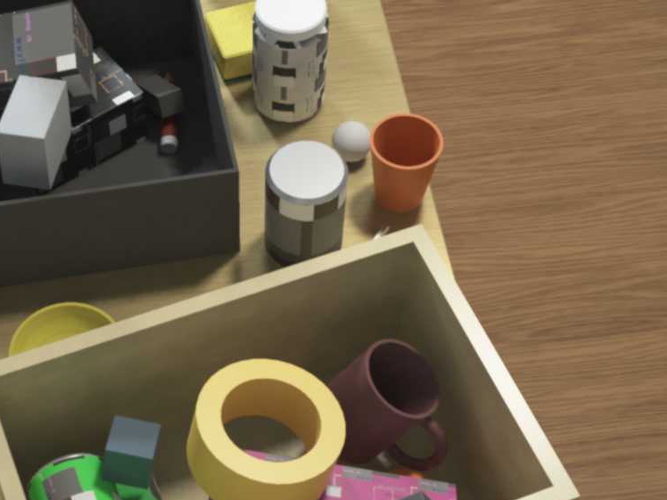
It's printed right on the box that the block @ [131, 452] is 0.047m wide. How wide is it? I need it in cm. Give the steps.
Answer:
Actual size ≈ 4.7 cm (given)
No estimate is needed, so the answer is 4.7 cm.
